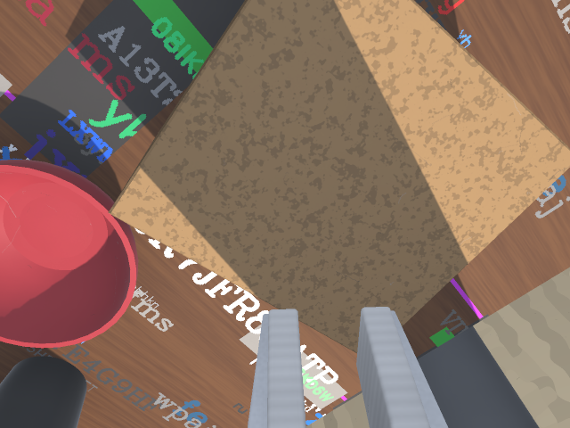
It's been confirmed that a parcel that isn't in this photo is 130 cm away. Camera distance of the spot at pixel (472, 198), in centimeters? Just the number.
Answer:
16.8
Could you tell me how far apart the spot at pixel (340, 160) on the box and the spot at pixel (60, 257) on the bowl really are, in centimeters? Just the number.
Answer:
18.8
